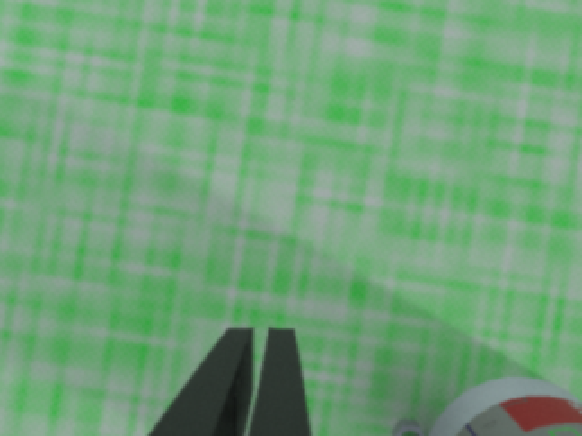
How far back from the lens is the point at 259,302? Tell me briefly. 0.183 meters.
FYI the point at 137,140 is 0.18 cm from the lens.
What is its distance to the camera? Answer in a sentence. About 0.177 meters, going by the photo. Is 0.18 cm a typo?
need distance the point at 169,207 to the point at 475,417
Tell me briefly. Estimated: 0.12 meters.
